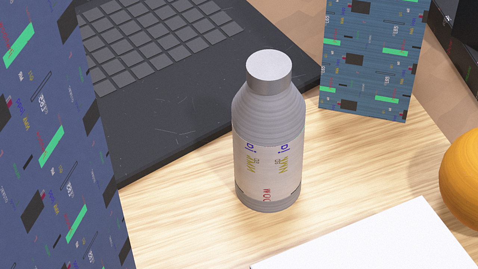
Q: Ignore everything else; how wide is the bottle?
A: 5 centimeters
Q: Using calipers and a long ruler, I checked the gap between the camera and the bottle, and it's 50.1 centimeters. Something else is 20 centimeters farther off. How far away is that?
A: 70.1 centimeters
